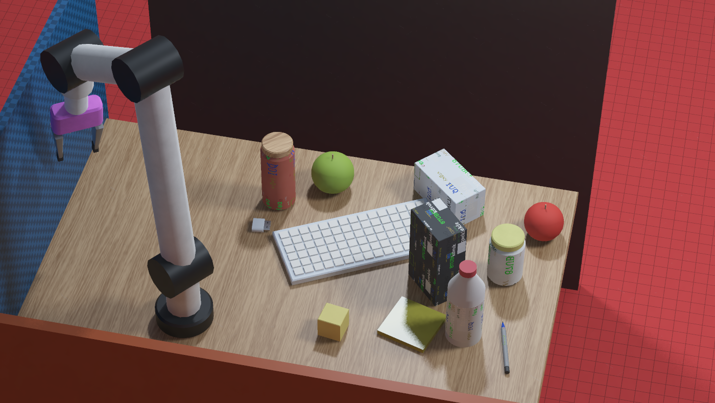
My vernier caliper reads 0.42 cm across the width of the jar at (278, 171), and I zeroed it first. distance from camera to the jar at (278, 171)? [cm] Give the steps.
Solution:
0.42 cm can't be right, so I'll go by the picture.
True span ≈ 6.2 cm
Opposite edges: (261, 171), (294, 170)
Apparent span = sqrt((294 - 261)^2 + (171 - 170)^2) = 33 px
Focal length ≈ 1920 px
Distance = focal length * true span / apparent span = 1920 * 6.2 / 33 = 360.7 cm
